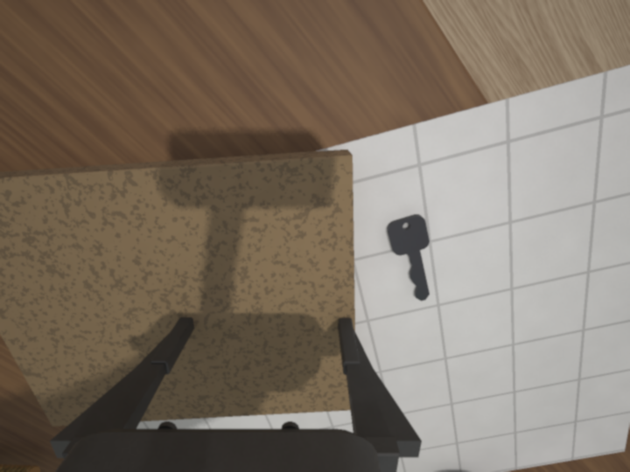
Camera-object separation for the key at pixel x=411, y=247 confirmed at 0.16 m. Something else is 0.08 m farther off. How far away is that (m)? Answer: That would be 0.24 m.
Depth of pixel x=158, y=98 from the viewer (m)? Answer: 0.137 m from the camera.
